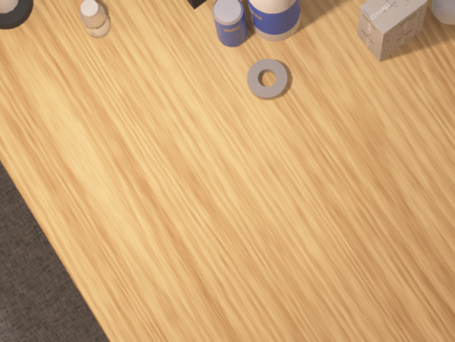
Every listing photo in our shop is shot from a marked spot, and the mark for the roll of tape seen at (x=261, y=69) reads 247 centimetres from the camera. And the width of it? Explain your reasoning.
Distance from the camera = 247.0 cm, as given
Opposite edges: (247, 79), (286, 79)
Size in pixels = 286 − 247 = 39 px
Focal length ≈ 1420 px
Real size = distance from the camera × size in pixels ÷ focal length = 247.0 × 39 ÷ 1420 = 6.8 cm
